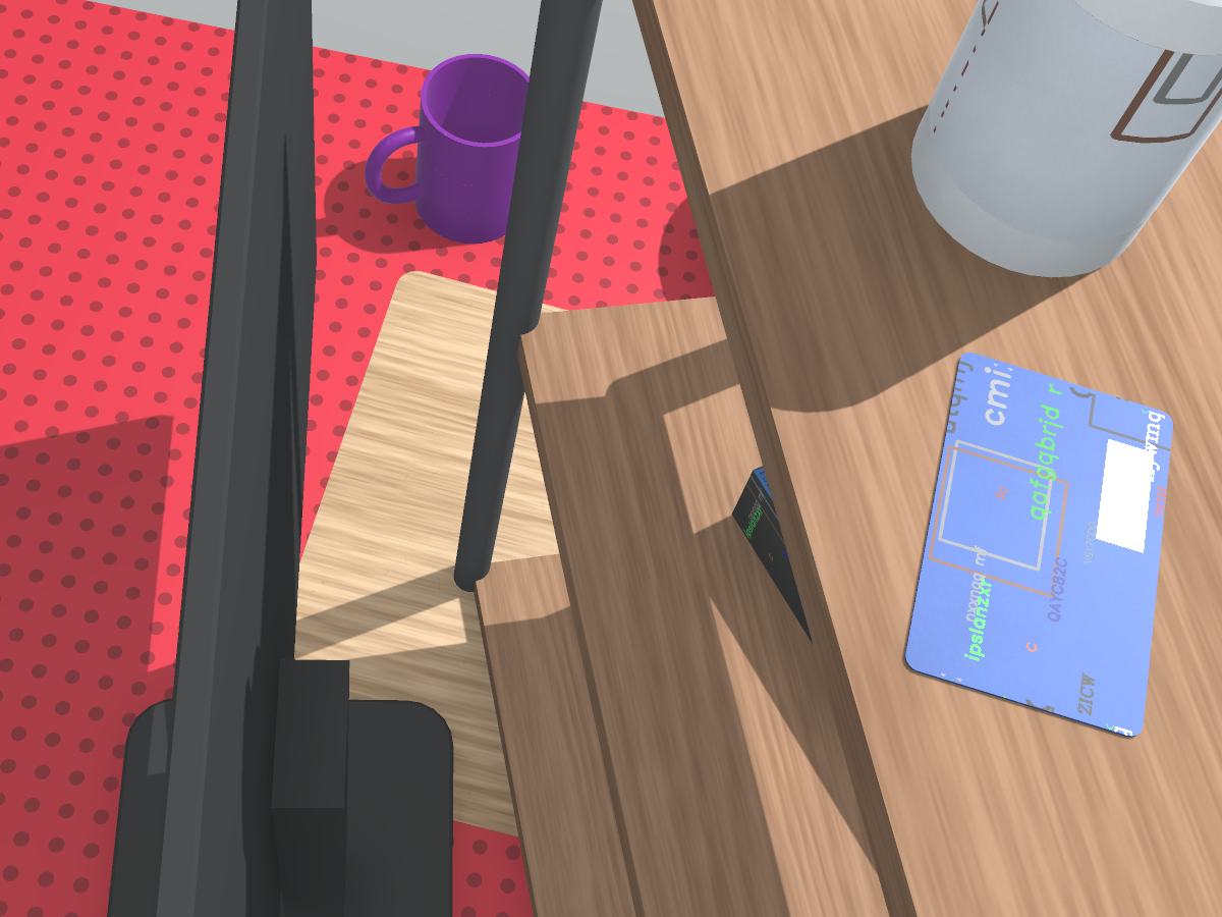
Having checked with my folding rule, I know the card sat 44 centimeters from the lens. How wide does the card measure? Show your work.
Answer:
Depth = 44.0 cm (your figure)
Endpoints: (929, 522), (1158, 564)
Span in the image = √((1158 − 929)² + (564 − 522)²) = 233 px
Focal length ≈ 1610 px
Actual span = depth × span in the image ÷ focal length = 44.0 × 233 ÷ 1610 = 6.4 cm
